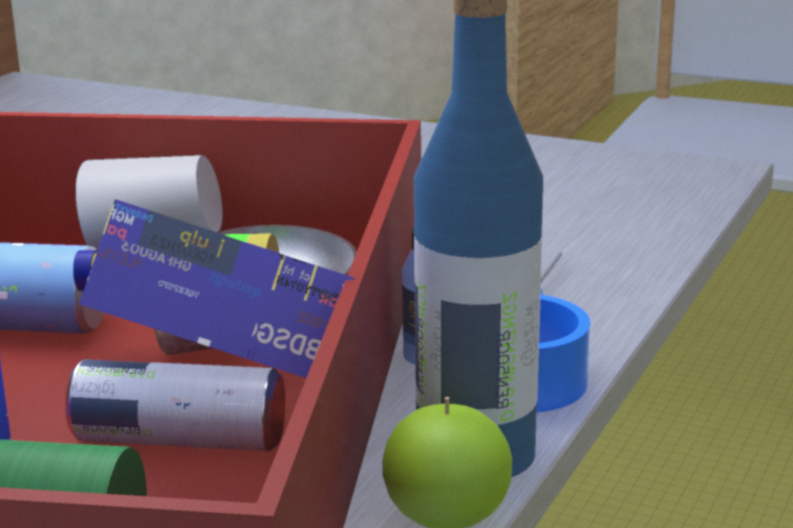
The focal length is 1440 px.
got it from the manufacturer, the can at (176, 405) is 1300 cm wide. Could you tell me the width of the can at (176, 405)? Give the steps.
1300 cm can't be right, so I'll go by the picture.
Depth ≈ 91.6 cm
Opposite edges: (173, 445), (177, 364)
Apparent size = sqrt((177 - 173)^2 + (445 - 364)^2) = 81 px
Physical size = depth * apparent size / focal length = 91.6 * 81 / 1440 = 5.2 cm
